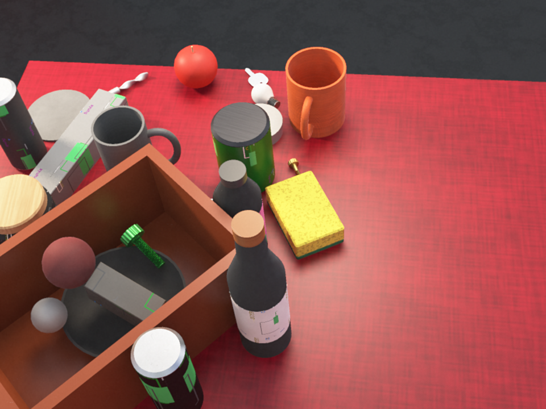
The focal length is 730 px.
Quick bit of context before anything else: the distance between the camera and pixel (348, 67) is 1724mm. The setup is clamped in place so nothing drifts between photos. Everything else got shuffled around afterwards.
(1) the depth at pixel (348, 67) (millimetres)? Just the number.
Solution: 1724
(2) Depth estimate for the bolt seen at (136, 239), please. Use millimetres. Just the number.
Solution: 653
